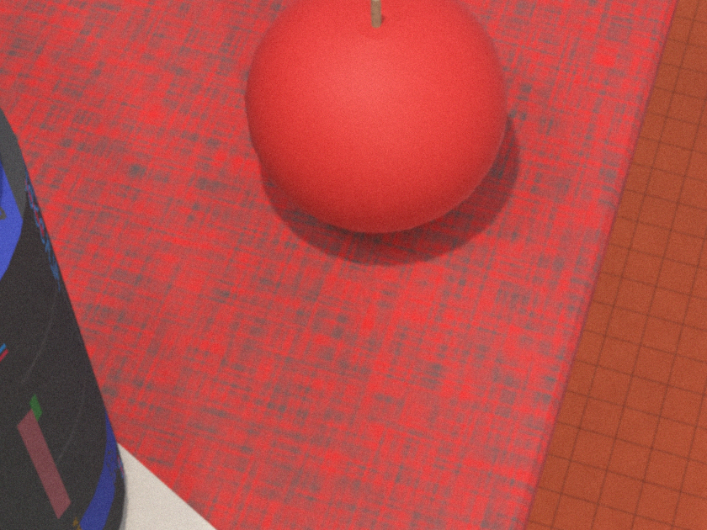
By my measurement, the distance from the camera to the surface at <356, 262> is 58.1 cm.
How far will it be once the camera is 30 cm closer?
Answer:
28.1 cm
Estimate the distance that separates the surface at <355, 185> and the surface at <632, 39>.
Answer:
~16.1 cm
